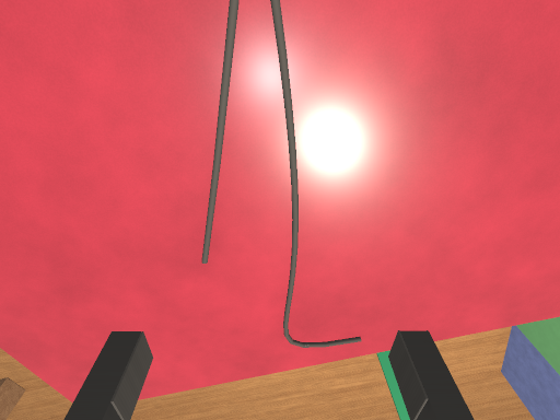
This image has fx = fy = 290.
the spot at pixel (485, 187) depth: 17.6 centimeters
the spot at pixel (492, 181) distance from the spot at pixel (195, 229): 18.6 centimeters
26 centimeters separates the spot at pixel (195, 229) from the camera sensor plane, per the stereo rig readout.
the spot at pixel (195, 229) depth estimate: 26 centimeters
